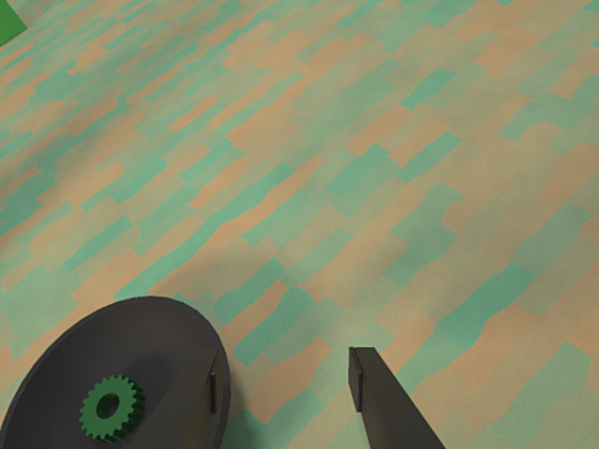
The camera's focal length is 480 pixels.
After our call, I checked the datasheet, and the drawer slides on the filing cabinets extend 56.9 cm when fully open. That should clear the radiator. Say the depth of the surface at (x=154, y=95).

32 cm

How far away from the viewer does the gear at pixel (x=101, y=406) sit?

18.4 cm

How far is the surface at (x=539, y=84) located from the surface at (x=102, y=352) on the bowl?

23.4 cm

